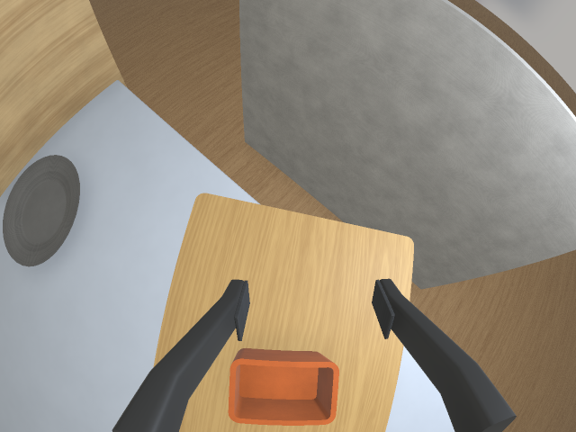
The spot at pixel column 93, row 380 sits 267 mm from the camera.
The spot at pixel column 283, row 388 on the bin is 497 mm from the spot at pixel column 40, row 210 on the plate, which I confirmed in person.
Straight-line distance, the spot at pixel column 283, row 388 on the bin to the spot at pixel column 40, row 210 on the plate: 497 mm.
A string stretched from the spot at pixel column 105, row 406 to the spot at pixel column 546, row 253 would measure 948 mm.
